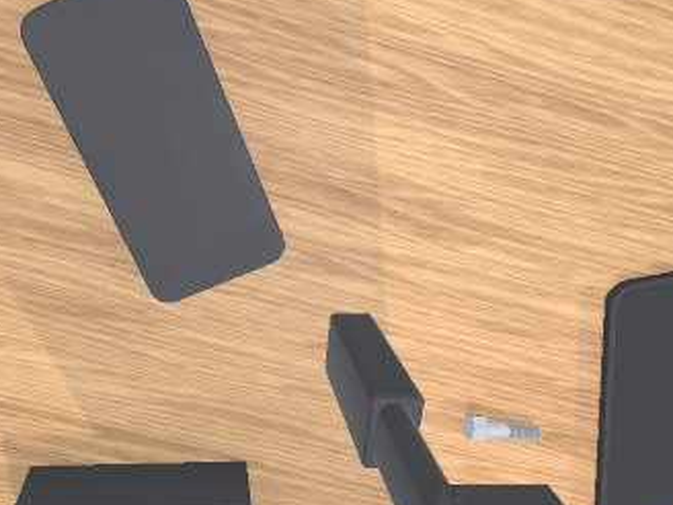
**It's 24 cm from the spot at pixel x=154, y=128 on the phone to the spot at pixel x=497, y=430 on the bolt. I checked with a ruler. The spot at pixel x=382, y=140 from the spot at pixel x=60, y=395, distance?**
21 cm

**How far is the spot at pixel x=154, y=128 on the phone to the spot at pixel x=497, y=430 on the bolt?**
24 cm

